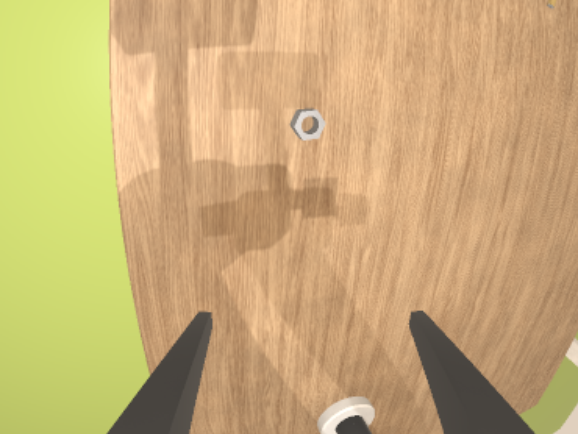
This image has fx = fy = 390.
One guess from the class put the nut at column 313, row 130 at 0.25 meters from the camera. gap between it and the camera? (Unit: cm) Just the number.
33.8

